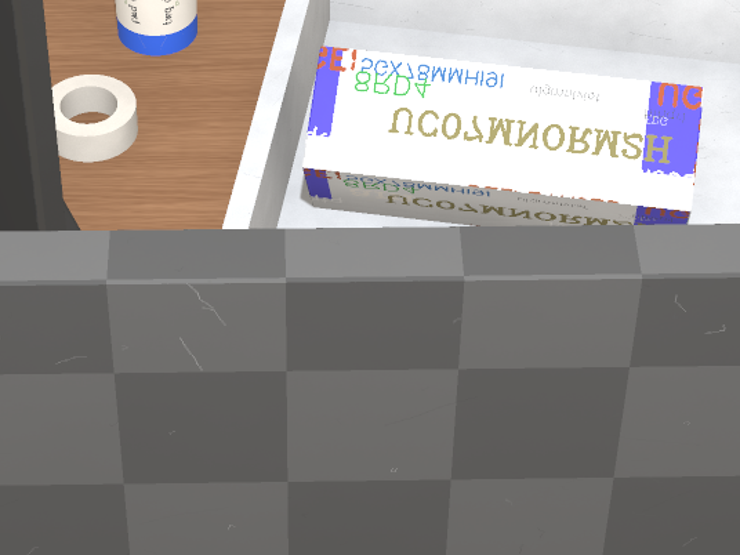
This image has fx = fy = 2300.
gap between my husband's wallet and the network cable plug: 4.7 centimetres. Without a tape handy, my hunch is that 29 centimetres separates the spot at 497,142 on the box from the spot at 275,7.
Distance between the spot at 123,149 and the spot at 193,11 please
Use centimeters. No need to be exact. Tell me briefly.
roughly 11 centimetres
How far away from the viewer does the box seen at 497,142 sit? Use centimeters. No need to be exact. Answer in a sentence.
That's 117 centimetres.
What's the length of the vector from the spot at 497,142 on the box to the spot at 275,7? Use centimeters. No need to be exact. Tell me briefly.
About 25 centimetres, straight-line.
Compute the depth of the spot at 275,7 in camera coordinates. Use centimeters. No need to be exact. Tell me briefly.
Estimated at 136 centimetres.
